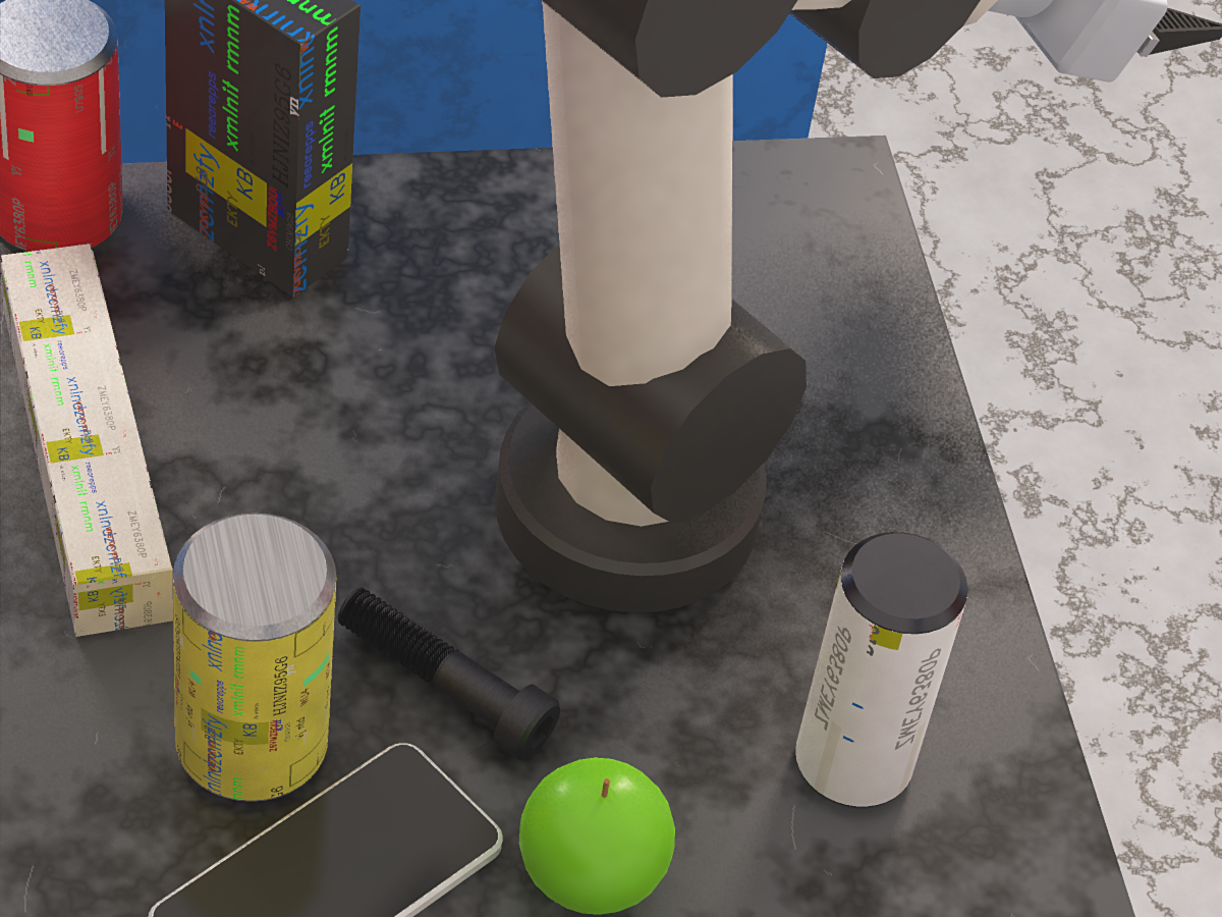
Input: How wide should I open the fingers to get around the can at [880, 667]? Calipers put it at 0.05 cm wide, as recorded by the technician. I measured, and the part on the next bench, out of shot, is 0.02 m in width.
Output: 0.05 cm can't be right. It looks like about 0.05 m.
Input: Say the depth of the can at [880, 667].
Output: 1.23 m
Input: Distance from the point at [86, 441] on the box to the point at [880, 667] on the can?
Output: 0.38 m
